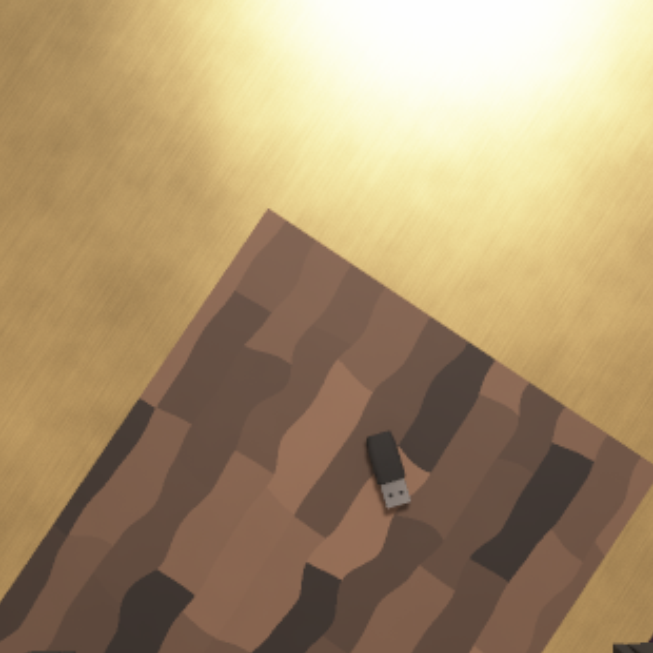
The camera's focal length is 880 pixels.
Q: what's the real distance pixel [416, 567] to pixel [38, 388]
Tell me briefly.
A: Looks like 20.5 cm.
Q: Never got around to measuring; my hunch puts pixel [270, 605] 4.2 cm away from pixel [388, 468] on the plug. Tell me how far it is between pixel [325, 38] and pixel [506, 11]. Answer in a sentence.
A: The distance is about 9.1 cm.
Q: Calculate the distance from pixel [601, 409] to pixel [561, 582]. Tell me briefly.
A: Approximately 8.6 cm.
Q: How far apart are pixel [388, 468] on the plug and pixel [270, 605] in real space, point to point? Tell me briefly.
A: Roughly 8.8 cm in a straight line.
